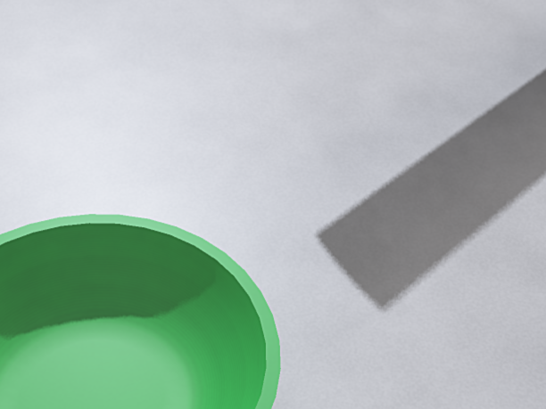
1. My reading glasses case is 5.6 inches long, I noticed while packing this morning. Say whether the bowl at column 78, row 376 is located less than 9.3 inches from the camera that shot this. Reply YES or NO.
YES.
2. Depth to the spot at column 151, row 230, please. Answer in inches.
8.3 inches.
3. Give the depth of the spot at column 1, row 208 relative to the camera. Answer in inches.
9.5 inches.
